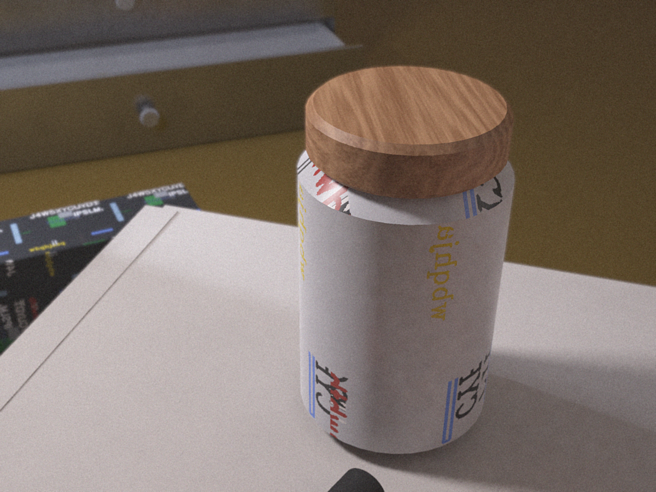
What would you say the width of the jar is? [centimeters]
5.7 cm

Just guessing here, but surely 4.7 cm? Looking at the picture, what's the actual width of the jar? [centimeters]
5.7 cm

